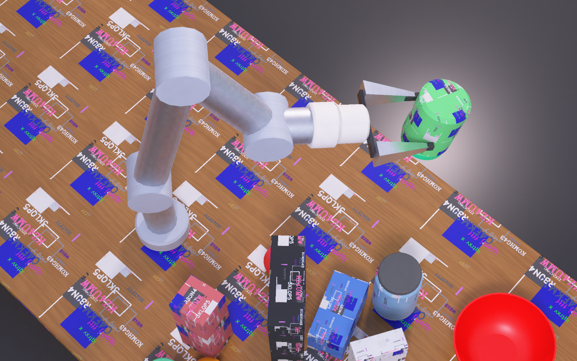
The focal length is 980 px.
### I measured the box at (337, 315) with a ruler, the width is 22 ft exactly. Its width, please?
That 22 ft doesn't fit this picture. I'd estimate 0.2 ft.

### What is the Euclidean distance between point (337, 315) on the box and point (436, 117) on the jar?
Looks like 1.3 ft.

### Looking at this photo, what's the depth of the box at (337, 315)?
The box at (337, 315) sits about 5.6 ft away.

